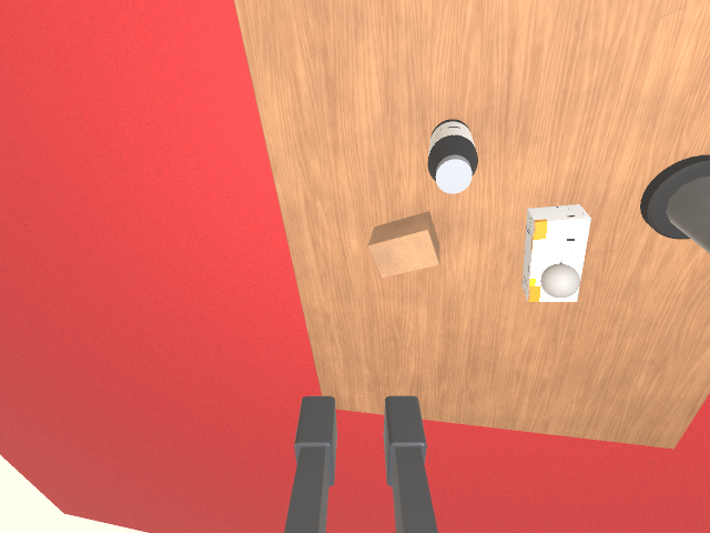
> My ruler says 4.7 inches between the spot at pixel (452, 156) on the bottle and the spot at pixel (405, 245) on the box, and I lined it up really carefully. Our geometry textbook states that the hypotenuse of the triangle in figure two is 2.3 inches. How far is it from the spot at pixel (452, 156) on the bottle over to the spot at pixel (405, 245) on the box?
I get 4.7 inches.
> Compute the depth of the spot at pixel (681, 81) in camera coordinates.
That's 10.8 inches.
